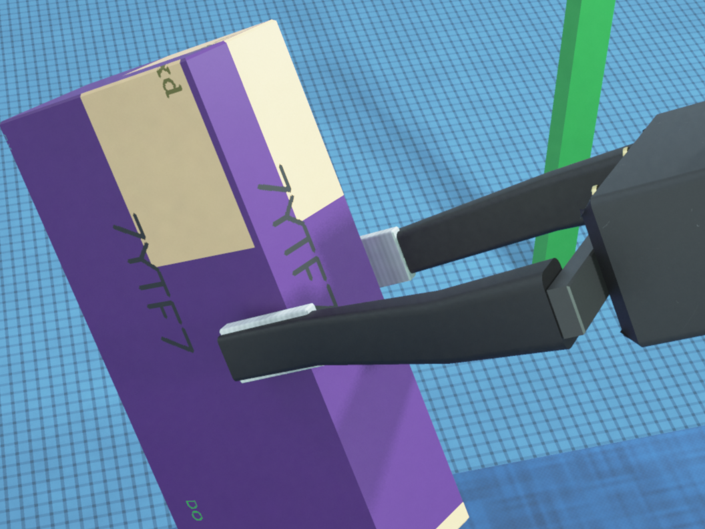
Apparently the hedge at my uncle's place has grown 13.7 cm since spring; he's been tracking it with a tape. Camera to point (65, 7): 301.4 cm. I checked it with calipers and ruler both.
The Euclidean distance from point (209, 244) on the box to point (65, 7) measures 263.5 cm.
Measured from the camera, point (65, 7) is 301.4 cm away.
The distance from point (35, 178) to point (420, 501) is 19.5 cm.
